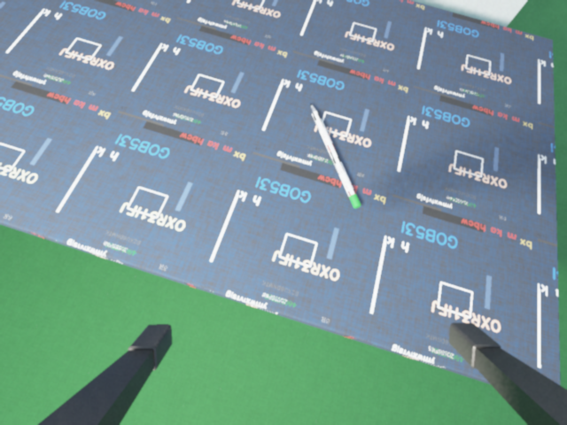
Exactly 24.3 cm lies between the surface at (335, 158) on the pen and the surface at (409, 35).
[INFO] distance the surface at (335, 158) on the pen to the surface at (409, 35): 24.3 cm
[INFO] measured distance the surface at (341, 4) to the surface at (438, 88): 18.9 cm
